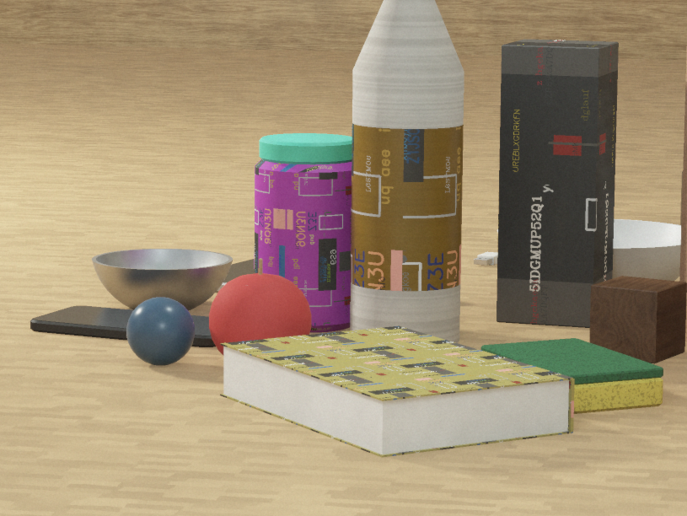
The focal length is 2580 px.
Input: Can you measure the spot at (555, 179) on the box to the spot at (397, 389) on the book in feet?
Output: approx 1.4 ft
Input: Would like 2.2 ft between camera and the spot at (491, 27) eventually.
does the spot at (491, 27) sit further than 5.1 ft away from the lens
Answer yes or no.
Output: yes
